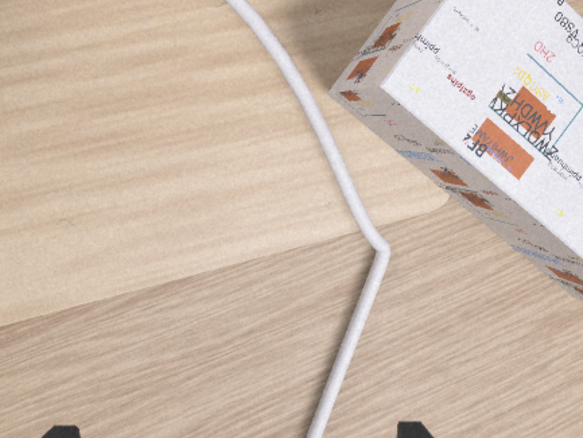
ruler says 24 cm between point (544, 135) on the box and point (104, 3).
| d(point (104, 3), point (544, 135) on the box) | 24 cm |
